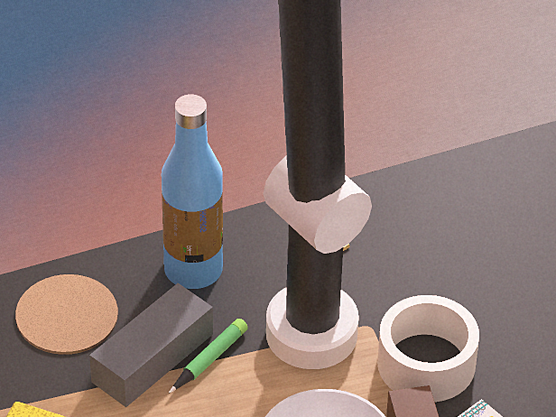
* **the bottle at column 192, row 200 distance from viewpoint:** 2.28 metres
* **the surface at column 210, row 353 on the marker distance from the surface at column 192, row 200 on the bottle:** 0.15 metres
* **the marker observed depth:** 2.3 metres
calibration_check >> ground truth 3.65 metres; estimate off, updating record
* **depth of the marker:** 3.65 metres
